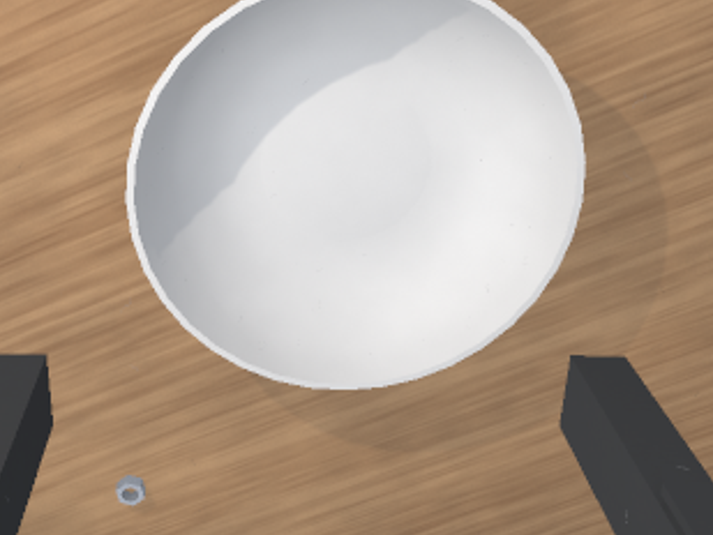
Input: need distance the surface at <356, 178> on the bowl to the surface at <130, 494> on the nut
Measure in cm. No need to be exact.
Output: 20 cm
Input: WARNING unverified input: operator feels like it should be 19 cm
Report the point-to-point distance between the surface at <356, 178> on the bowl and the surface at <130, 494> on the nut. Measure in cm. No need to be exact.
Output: 20 cm
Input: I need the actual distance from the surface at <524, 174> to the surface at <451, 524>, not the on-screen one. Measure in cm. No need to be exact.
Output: 21 cm
